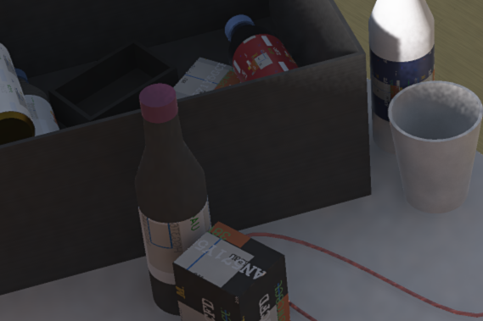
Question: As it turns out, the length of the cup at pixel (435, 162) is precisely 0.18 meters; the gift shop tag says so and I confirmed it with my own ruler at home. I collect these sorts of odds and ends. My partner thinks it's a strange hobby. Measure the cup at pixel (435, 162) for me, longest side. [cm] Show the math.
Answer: True size = 18.0 cm (given)
There's nothing to calculate: the length is 18.0 cm.
